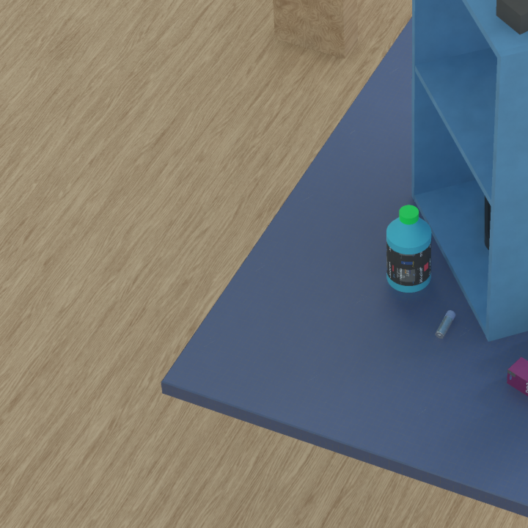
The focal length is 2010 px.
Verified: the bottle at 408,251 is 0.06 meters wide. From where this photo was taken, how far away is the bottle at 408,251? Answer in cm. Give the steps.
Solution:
Actual size ≈ 6.0 cm (as stated)
Endpoints: (386, 248), (430, 248)
Apparent size = 430 - 386 = 44 px
Distance from the camera = focal length * actual size / apparent size = 2010 * 6.0 / 44 = 274.1 cm
